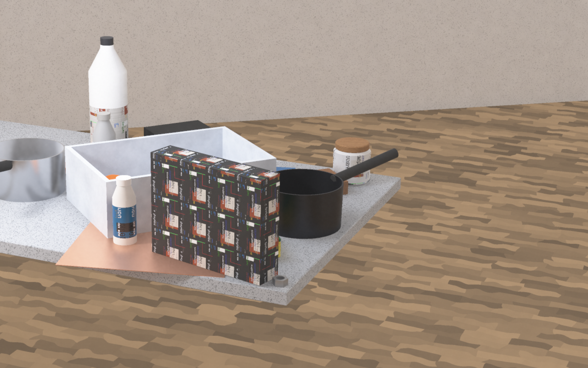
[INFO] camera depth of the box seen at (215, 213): 2.36 m.
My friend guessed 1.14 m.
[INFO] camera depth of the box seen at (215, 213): 2.36 m.
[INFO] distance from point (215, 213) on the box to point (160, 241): 0.16 m.
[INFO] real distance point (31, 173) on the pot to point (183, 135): 0.35 m.
